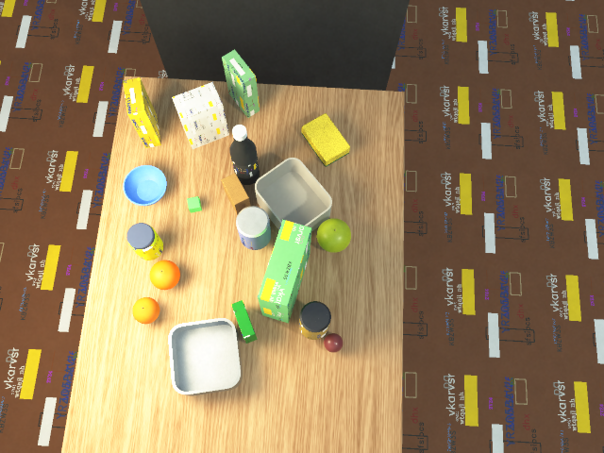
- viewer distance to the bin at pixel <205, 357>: 1.39 m
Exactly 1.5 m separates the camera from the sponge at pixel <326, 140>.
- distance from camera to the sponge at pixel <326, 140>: 1.5 m
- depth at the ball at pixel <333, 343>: 1.34 m
